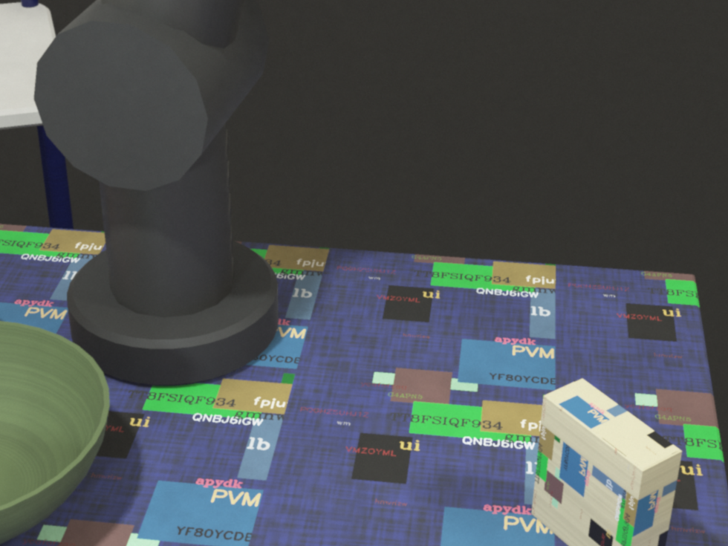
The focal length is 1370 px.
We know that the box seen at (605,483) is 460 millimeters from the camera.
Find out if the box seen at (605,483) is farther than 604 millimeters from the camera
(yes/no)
no

